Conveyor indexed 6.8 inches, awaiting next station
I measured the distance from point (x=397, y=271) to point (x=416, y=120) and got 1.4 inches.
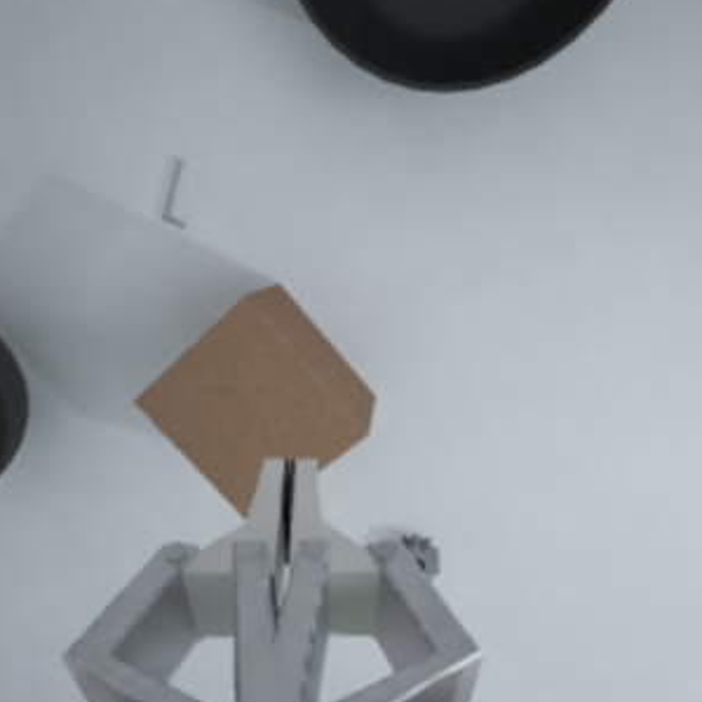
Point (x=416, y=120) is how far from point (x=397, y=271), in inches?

According to the information above, 1.4 inches.

